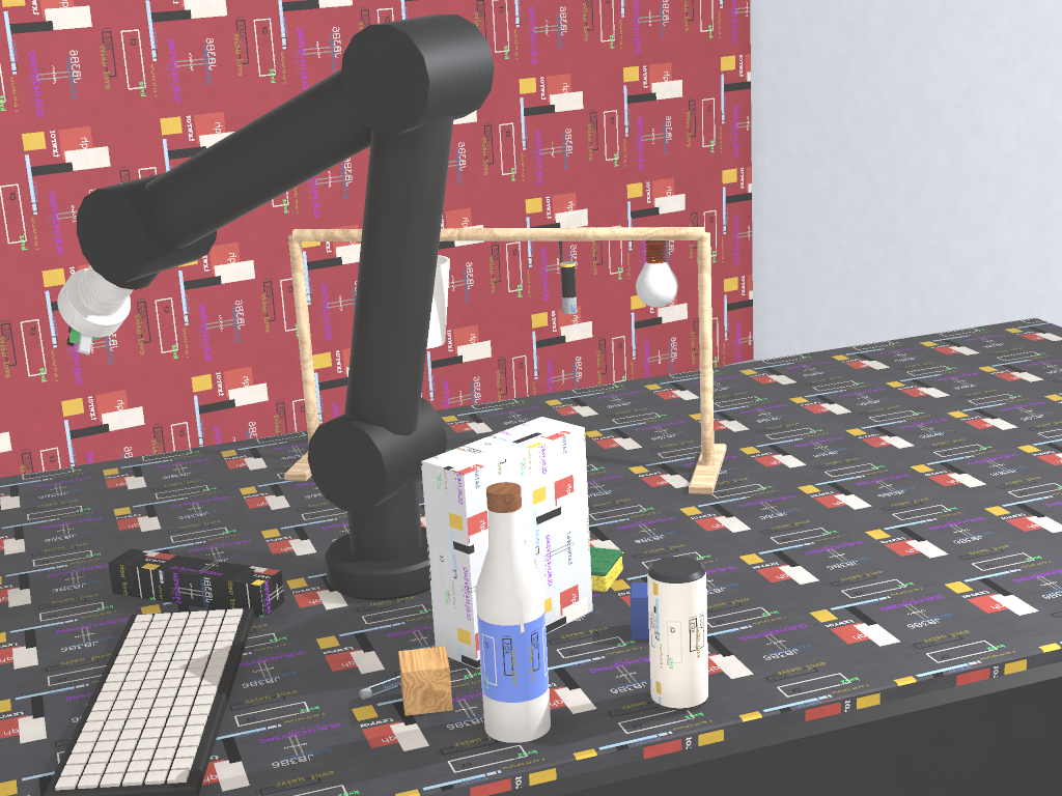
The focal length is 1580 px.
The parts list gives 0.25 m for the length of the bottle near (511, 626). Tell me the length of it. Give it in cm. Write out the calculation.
True size ≈ 25.0 cm (as stated)
So the length is 25.0 cm.
